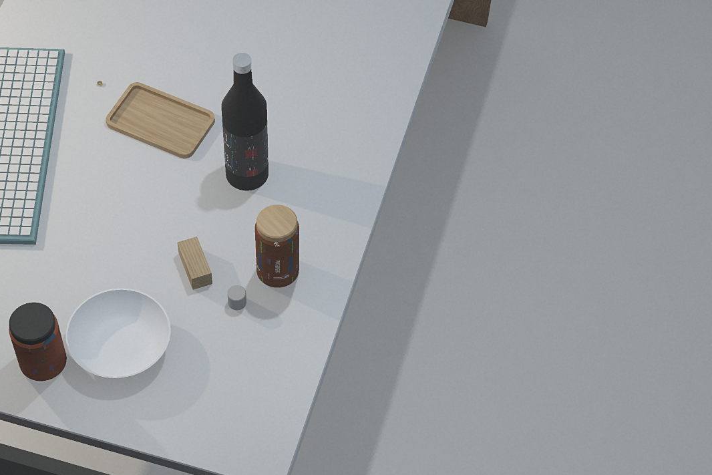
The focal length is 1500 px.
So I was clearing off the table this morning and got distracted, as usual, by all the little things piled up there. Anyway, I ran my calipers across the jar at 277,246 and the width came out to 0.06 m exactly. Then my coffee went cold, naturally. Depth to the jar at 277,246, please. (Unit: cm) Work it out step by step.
Real size = 6.0 cm (from the question)
Endpoints: (256, 246), (298, 246)
Size in pixels = 298 - 256 = 42 px
Distance = focal length × real size / size in pixels = 1500 × 6.0 / 42 = 214.3 cm
